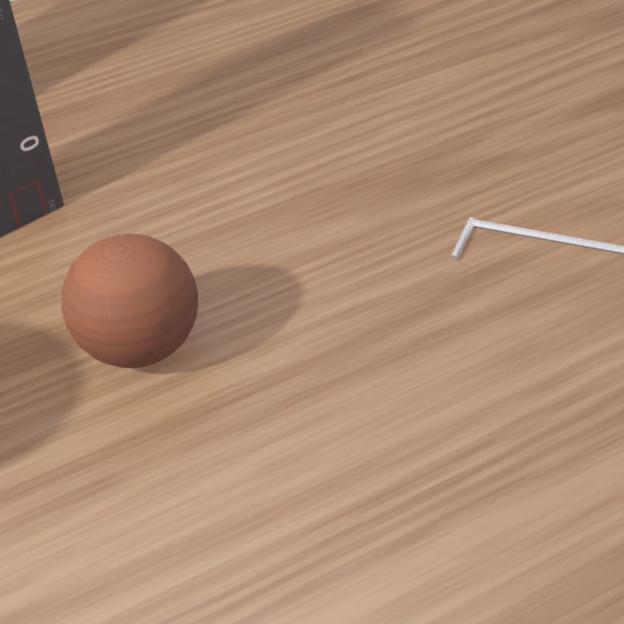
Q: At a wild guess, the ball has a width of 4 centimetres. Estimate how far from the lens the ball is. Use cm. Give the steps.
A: Actual span ≈ 5.5 cm
Opposite edges: (62, 300), (197, 300)
Span in pixels = 197 - 62 = 135 px
Focal length ≈ 1290 px
Distance from the camera = focal length × actual span / span in pixels = 1290 × 5.5 / 135 = 52.6 cm
